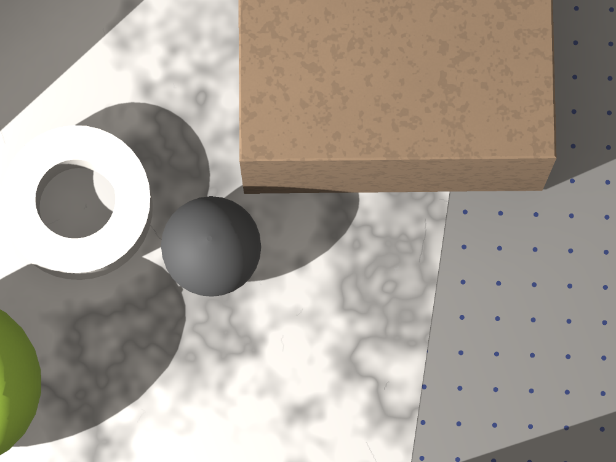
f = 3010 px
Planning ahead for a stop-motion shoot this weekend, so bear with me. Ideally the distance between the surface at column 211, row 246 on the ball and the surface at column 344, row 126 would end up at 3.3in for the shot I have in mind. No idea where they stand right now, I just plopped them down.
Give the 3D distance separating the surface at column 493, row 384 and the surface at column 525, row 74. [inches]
5.3
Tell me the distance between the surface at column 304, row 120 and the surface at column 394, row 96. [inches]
1.4
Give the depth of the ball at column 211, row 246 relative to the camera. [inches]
46.3
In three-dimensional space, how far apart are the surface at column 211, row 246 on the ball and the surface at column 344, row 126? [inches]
2.9
